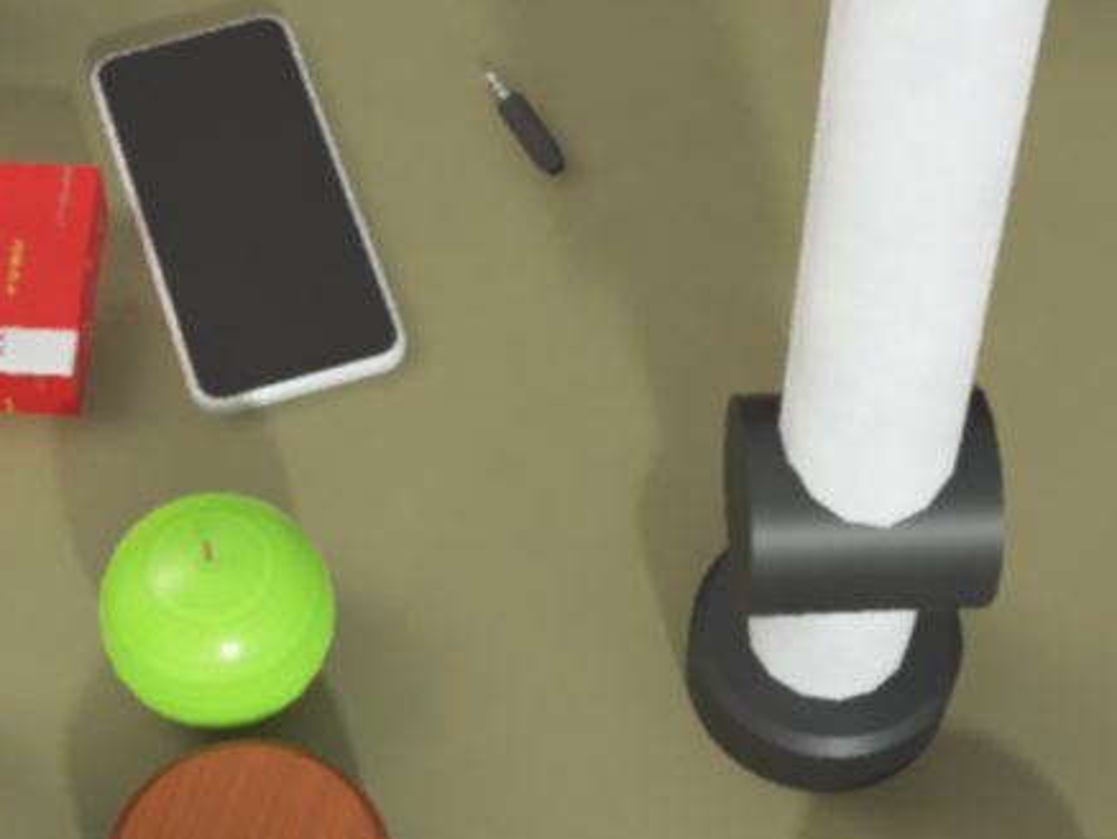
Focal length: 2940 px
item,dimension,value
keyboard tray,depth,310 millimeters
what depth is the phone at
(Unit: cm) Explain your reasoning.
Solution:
Physical span ≈ 7.2 cm
Opposite edges: (143, 246), (345, 181)
Span in the image = √((345 − 143)² + (246 − 181)²) = 212 px
Distance from the camera = focal length × physical span ÷ span in the image = 2940 × 7.2 ÷ 212 = 99.8 cm
